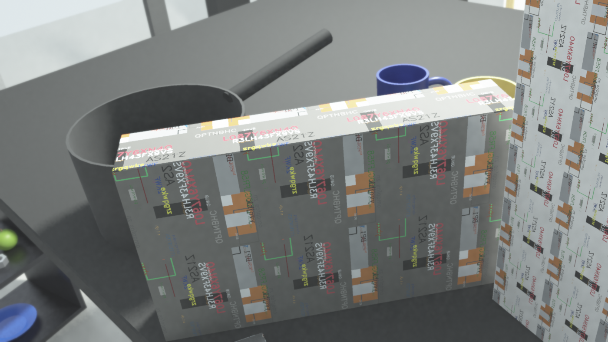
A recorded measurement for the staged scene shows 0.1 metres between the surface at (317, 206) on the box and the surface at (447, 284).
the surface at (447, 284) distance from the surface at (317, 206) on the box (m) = 0.1
